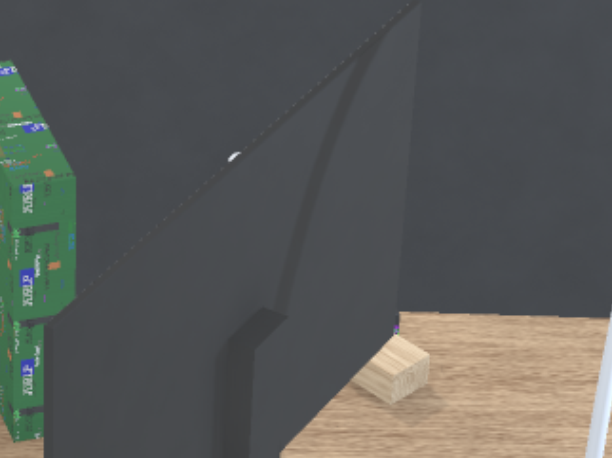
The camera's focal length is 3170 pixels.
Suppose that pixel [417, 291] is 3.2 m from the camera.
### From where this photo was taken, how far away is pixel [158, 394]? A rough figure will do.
2.3 m.

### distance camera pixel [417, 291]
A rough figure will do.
3.2 m.

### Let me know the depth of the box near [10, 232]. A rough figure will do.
2.5 m.

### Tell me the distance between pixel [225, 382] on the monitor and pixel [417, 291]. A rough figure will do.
0.8 m.

